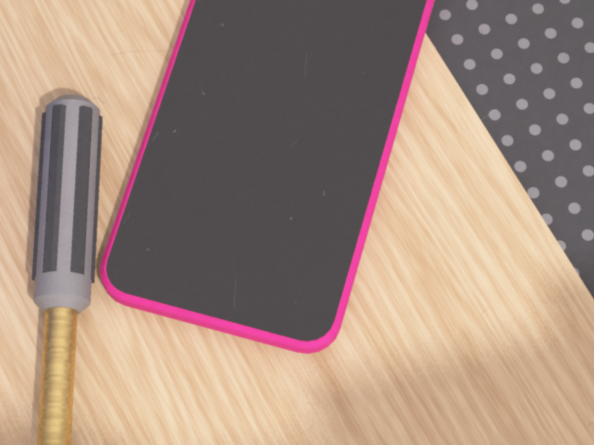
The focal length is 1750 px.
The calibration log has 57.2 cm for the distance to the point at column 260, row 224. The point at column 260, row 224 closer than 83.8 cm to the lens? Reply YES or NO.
YES.
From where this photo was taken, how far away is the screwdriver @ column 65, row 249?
55.9 cm.
